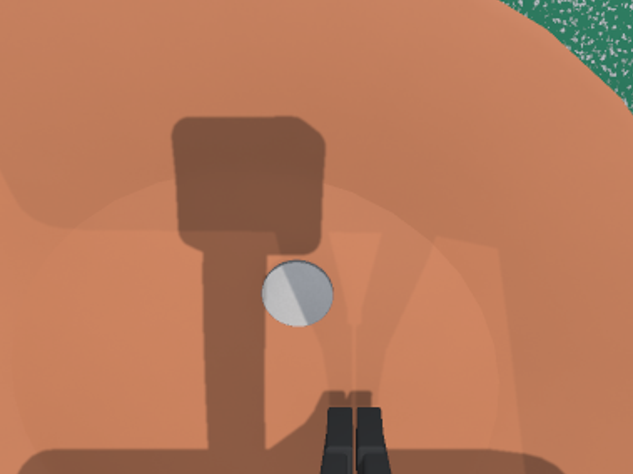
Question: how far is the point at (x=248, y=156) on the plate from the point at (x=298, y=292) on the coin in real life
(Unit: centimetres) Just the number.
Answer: 3.7

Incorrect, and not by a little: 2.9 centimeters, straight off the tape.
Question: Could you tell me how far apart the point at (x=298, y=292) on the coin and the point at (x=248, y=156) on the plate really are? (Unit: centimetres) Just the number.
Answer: 2.9

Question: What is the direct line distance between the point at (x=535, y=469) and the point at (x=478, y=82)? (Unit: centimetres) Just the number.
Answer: 8.8

